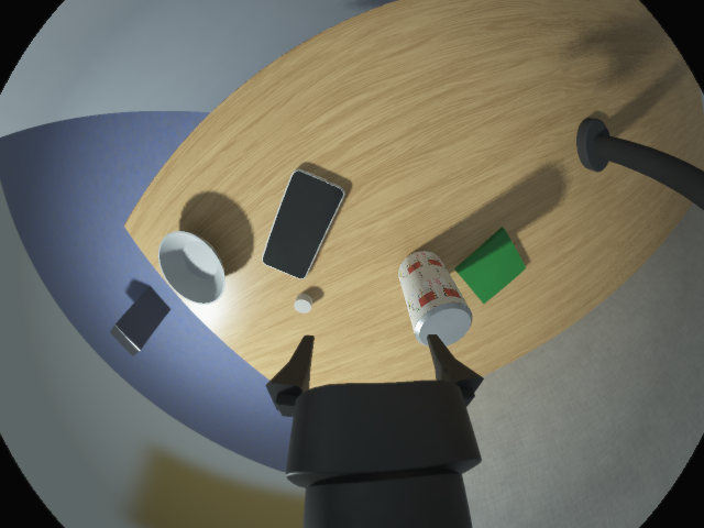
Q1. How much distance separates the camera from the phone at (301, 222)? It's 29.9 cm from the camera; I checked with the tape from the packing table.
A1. The phone at (301, 222) sits 29.9 cm from the camera.

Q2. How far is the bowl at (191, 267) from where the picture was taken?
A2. In camera coordinates, the bowl at (191, 267) has a depth of 33.8 cm.

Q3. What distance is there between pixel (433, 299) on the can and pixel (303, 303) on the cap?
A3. Pixel (433, 299) on the can and pixel (303, 303) on the cap are 19.8 cm apart.

